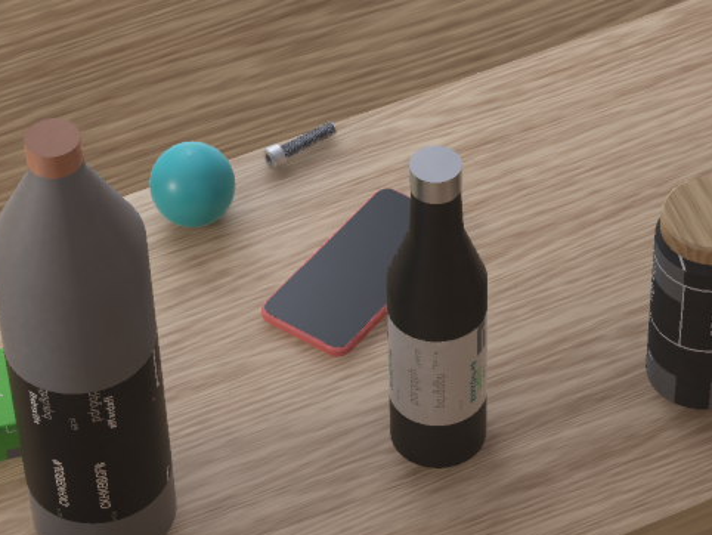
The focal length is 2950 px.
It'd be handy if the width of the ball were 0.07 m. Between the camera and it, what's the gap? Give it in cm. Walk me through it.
True size ≈ 5.5 cm
Opposite edges: (162, 154), (222, 214)
Size in pixels = √((222 − 162)² + (214 − 154)²) = 85 px
Distance = focal length × true size ÷ size in pixels = 2950 × 5.5 ÷ 85 = 190.9 cm
